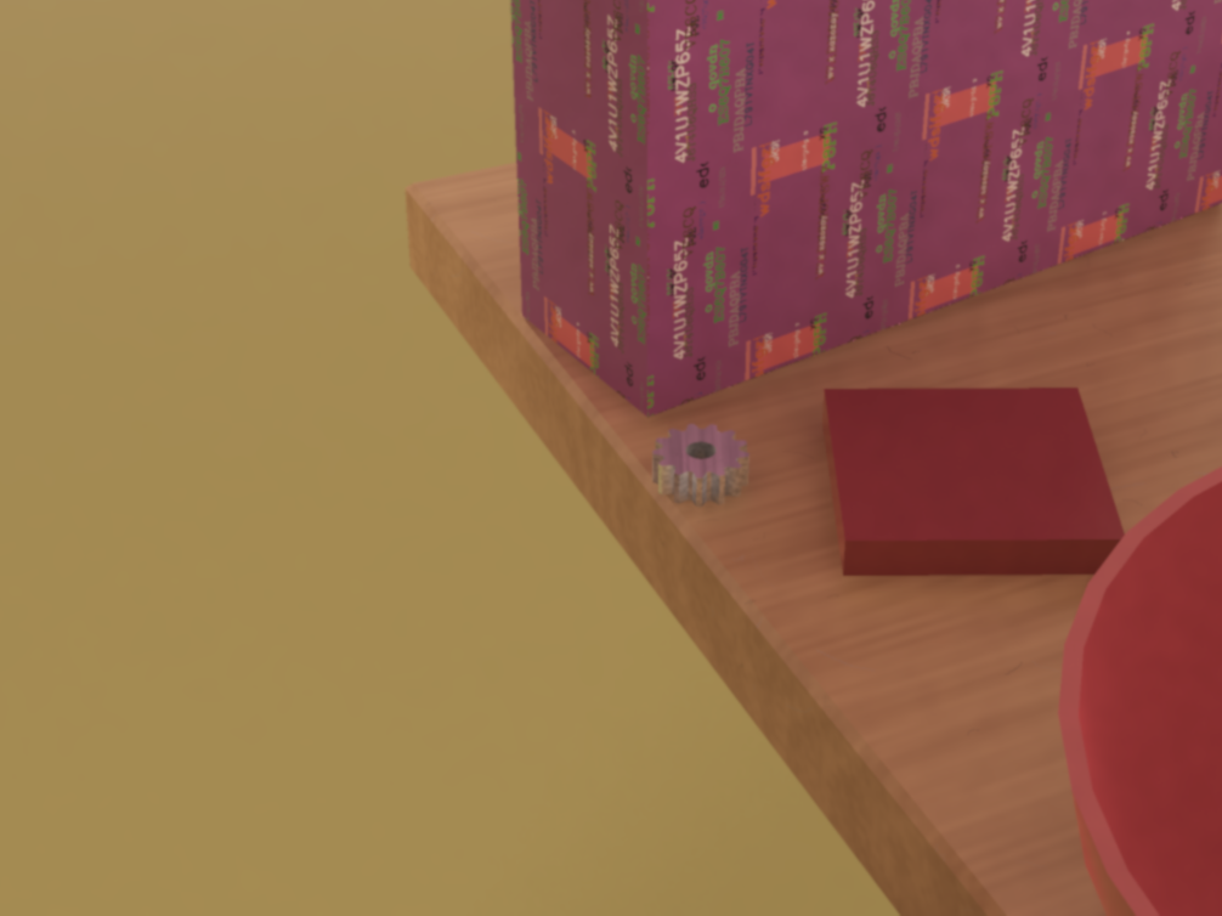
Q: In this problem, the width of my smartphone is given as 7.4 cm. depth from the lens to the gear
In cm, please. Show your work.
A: Physical size ~ 2.1 cm
Edge pixels: (652, 465), (747, 465)
Size in the image = 747 - 652 = 95 px
Focal length ~ 2180 px
Depth = focal length * physical size / size in the image = 2180 * 2.1 / 95 = 48.2 cm
